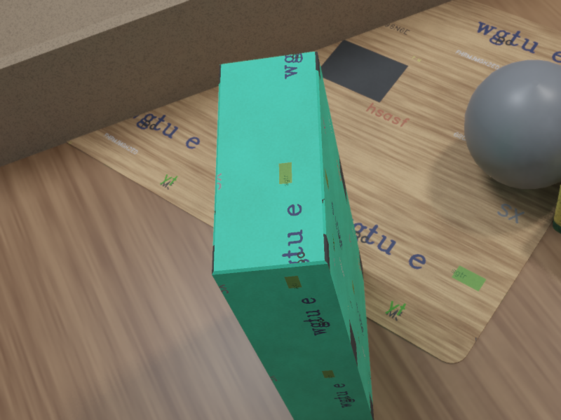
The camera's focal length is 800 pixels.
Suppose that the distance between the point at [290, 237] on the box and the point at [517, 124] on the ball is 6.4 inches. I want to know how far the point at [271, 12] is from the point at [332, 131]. Straight-line distance, the point at [271, 12] to the point at [332, 131]: 6.5 inches.
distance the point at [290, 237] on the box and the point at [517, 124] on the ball As the crow flies, the point at [290, 237] on the box to the point at [517, 124] on the ball is 6.4 inches.
